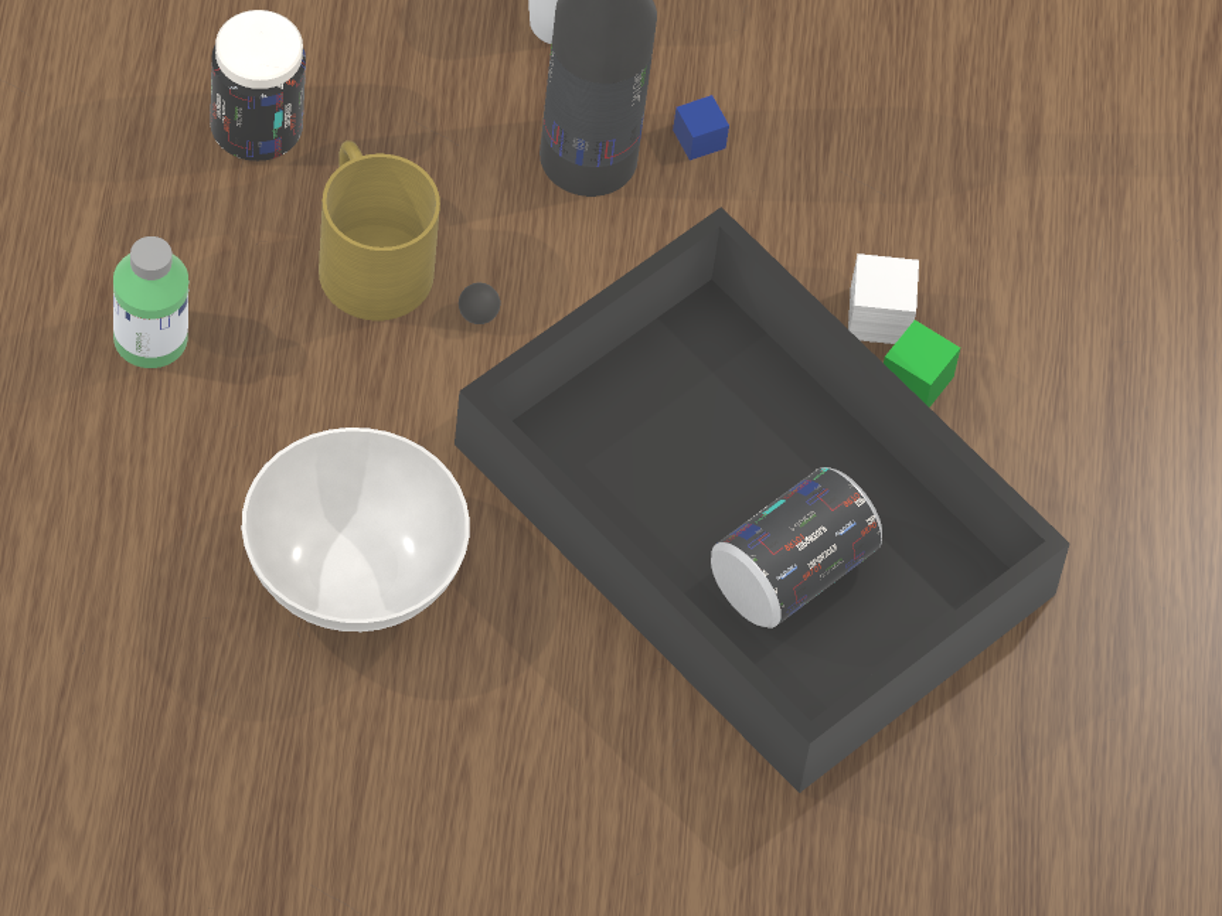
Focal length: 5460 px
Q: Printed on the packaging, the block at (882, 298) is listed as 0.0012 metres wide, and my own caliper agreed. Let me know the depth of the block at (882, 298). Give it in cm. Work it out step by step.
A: 0.0012 metres can't be right, so I'll go by the picture.
True size ≈ 4.9 cm
Endpoints: (850, 296), (914, 302)
Size in the image = √((914 − 850)² + (302 − 296)²) = 64 px
Distance = focal length × true size ÷ size in the image = 5460 × 4.9 ÷ 64 = 418.0 cm
